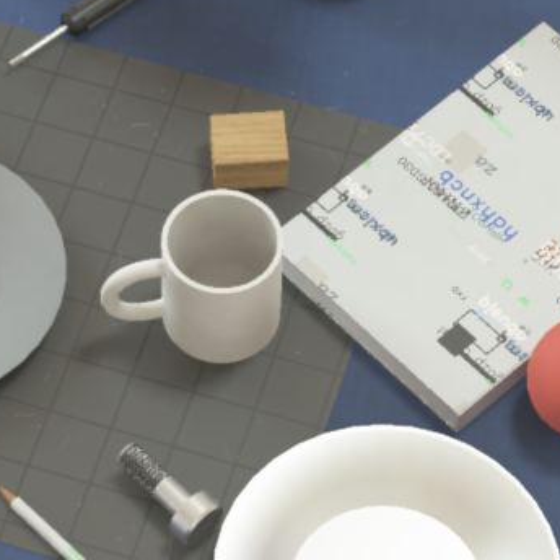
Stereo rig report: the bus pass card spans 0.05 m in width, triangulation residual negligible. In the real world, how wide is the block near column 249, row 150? about 0.04 m
